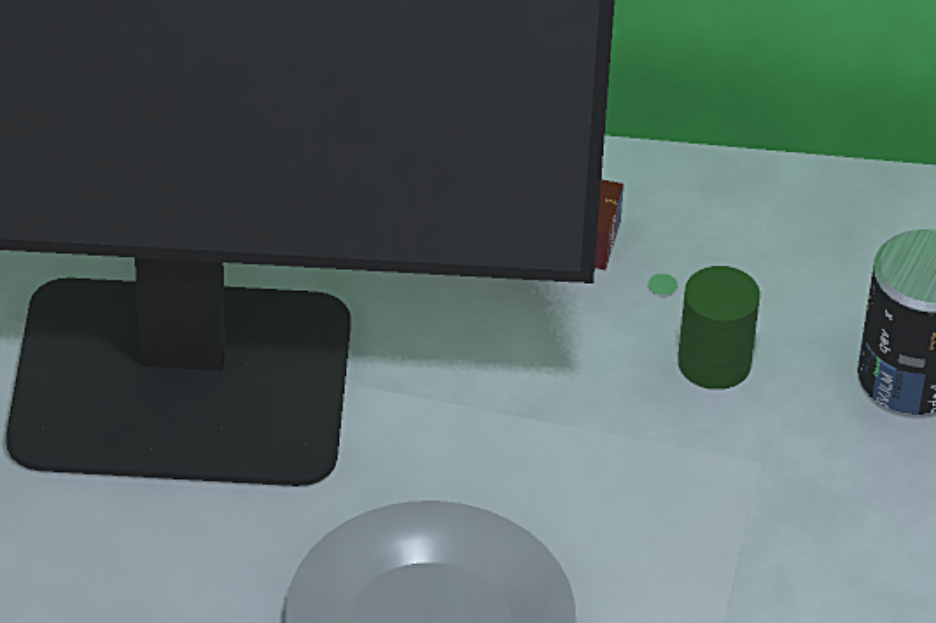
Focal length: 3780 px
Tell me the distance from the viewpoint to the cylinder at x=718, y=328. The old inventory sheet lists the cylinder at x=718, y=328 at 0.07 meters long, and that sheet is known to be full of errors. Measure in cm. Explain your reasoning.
Actual span ≈ 8.2 cm
Edge pixels: (710, 387), (725, 267)
Span in pixels = sqrt((725 - 710)^2 + (387 - 267)^2) = 121 px
Depth = focal length * actual span / span in pixels = 3780 * 8.2 / 121 = 256.2 cm
